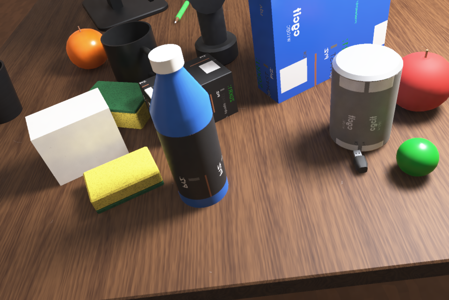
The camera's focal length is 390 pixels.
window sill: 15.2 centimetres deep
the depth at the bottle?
Maybe 37.1 centimetres.
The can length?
Approximately 12.5 centimetres.
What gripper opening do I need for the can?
Around 7.1 centimetres, I'd say.
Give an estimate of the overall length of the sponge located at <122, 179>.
My estimate is 8.6 centimetres.
